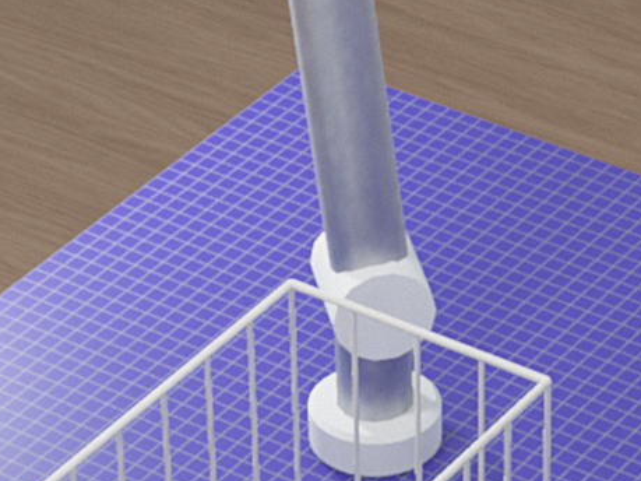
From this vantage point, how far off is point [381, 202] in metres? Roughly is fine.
2.5 meters
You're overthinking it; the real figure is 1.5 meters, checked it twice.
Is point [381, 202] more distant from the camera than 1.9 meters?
no
